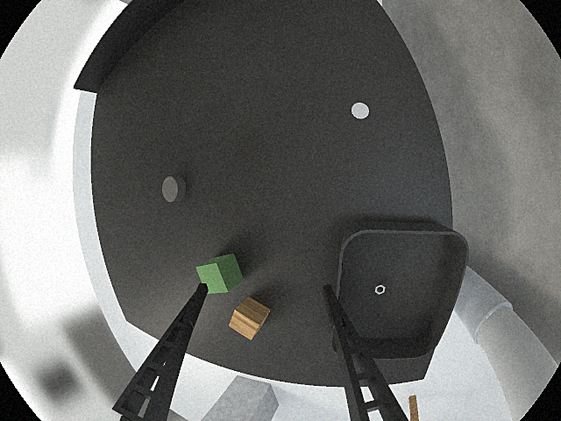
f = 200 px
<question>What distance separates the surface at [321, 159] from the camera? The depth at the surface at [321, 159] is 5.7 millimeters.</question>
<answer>That 5.7 millimeters doesn't fit this picture. I'd estimate 237 millimeters.</answer>
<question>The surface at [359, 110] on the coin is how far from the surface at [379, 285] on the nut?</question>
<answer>221 millimeters.</answer>
